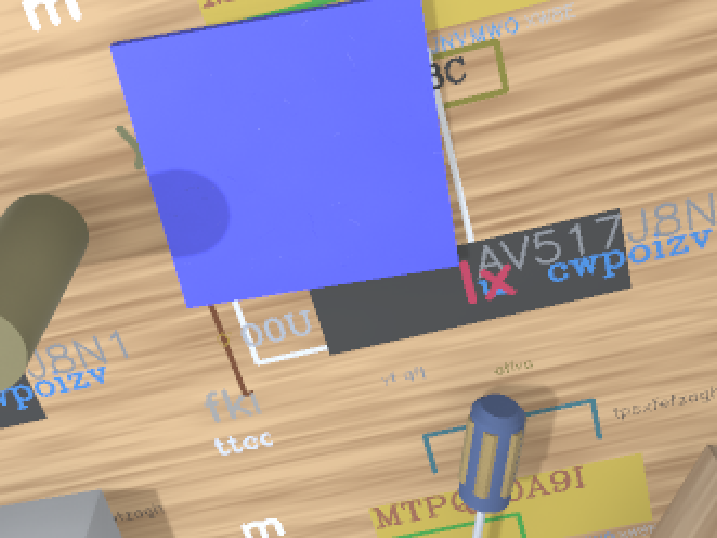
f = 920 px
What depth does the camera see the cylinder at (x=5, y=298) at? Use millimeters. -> 233 mm
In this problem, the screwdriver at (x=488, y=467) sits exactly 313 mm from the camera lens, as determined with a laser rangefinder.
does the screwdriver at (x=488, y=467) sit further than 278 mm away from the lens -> yes
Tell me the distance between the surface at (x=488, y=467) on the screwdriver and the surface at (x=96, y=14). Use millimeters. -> 190 mm
